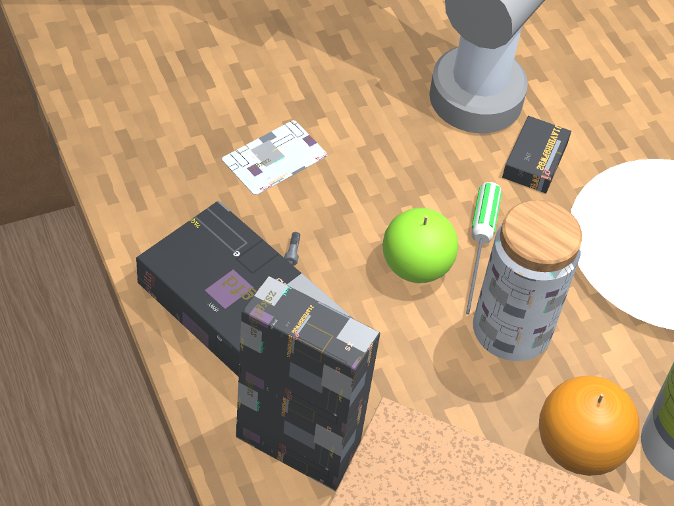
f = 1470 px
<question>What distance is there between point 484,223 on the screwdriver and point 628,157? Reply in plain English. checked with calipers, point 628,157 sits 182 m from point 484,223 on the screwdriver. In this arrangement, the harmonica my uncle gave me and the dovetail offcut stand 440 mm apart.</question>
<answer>That 182 m doesn't fit this picture. I'd estimate 182 mm.</answer>
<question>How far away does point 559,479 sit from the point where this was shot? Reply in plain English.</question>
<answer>Looks like 1156 mm.</answer>
